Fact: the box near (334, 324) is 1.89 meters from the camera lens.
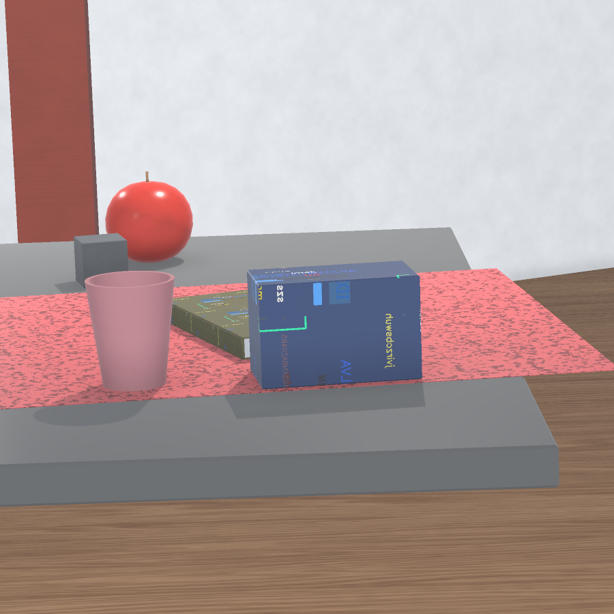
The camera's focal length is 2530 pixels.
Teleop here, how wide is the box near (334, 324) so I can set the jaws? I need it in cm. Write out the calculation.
Depth ≈ 189.0 cm (from the question)
Endpoints: (249, 330), (420, 319)
Size in the image = √((420 - 249)² + (330 - 319)²) = 171 px
Actual size = depth × size in the image / focal length = 189.0 × 171 / 2530 = 12.8 cm
